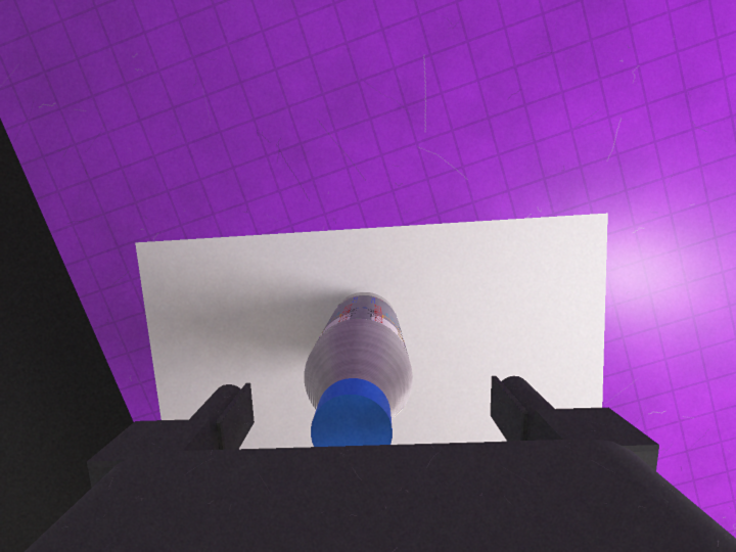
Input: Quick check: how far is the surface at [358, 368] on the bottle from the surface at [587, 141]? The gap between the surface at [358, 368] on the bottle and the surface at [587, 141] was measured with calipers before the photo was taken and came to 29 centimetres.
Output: 29 centimetres
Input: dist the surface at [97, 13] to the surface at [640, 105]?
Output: About 49 centimetres
